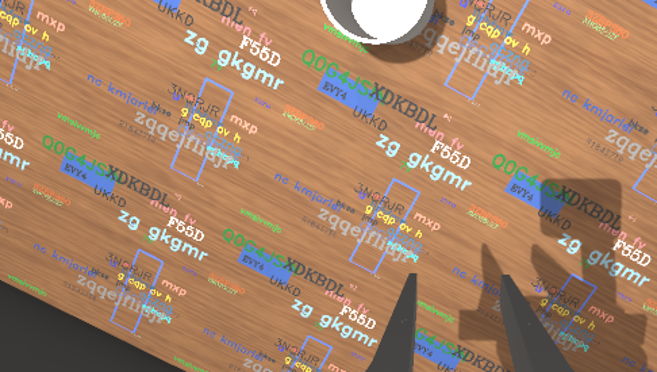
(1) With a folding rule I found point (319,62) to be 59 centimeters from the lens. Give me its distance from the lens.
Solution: 59 centimeters.
